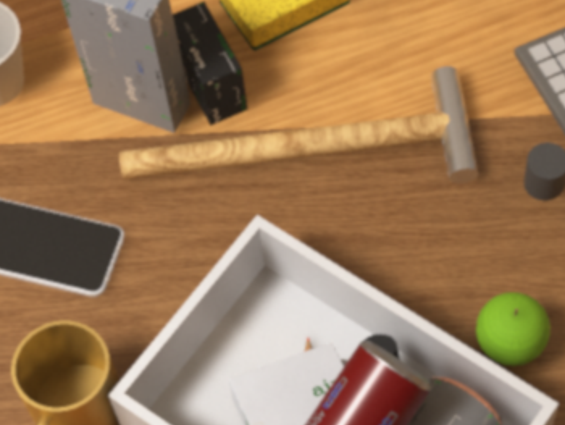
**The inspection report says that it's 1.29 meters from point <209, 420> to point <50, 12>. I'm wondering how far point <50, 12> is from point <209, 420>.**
1.29 meters

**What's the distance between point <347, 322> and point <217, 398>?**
0.13 meters

